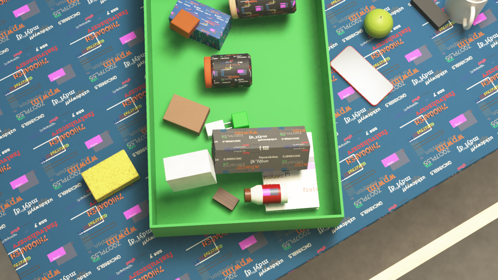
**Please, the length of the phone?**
0.5 ft

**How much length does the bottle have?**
0.3 ft

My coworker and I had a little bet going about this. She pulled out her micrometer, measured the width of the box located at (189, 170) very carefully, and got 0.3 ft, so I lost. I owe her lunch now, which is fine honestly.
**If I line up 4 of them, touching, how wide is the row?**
1.2 ft

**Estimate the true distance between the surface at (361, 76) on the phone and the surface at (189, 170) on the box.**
1.5 ft

